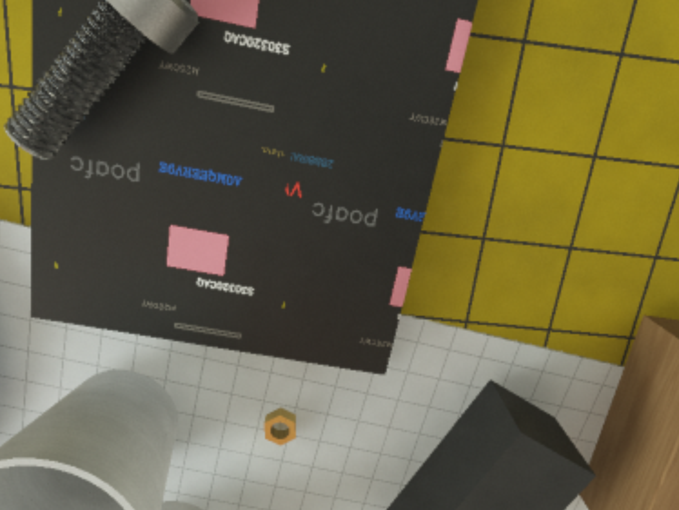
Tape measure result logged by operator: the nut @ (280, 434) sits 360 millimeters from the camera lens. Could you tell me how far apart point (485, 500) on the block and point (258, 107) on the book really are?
245 millimeters.
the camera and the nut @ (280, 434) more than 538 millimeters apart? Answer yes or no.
No.
